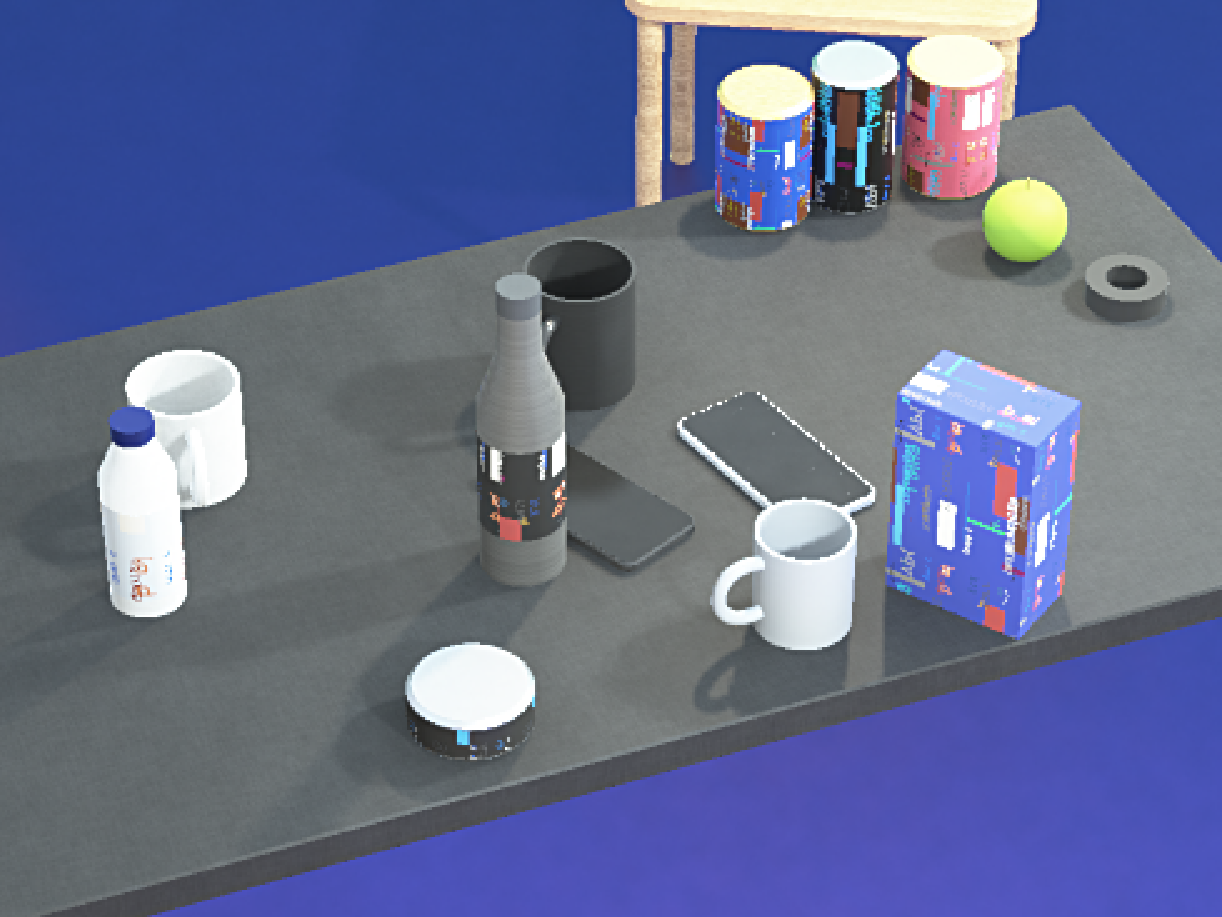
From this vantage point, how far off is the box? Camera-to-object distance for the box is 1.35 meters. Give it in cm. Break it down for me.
Depth = 135.0 cm (as stated)
Answer: 135.0 cm
